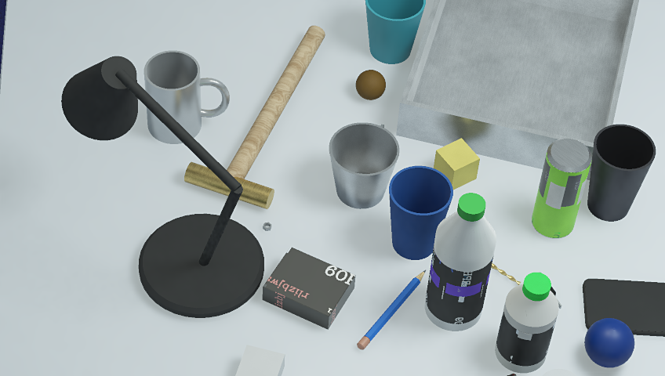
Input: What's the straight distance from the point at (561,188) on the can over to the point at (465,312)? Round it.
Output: roughly 0.2 m
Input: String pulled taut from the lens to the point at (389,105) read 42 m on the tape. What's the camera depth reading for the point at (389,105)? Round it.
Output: That 42 m doesn't fit this picture. I'd estimate 2 m.
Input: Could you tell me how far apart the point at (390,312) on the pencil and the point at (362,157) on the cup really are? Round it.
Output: roughly 0.2 m
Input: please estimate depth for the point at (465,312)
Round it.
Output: roughly 1.8 m
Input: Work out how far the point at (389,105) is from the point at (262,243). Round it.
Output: roughly 0.3 m
